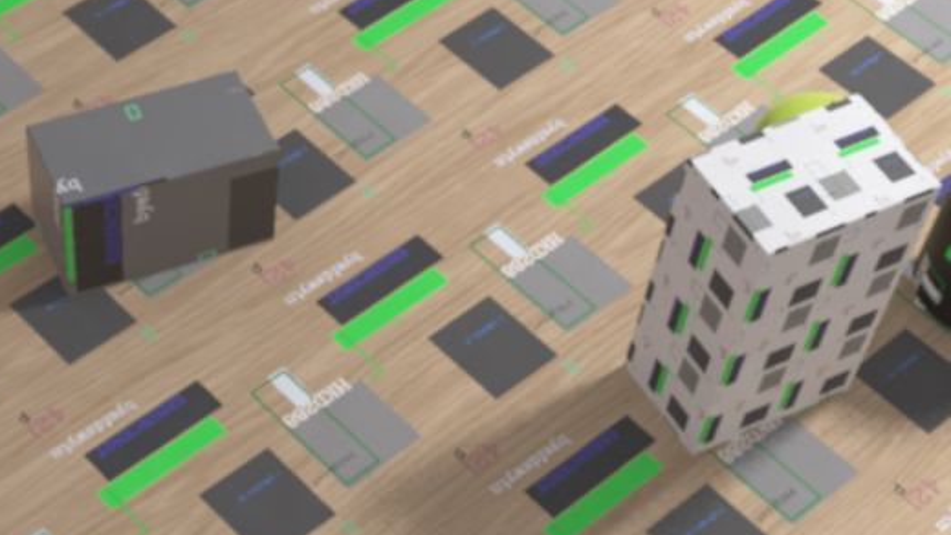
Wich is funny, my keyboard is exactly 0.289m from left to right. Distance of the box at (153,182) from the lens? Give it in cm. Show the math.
Real span ≈ 14.1 cm
Endpoints: (33, 216), (277, 145)
Span in the image = √((277 - 33)² + (216 - 145)²) = 254 px
Focal length ≈ 2060 px
Distance from the camera = focal length × real span / span in the image = 2060 × 14.1 / 254 = 114.4 cm
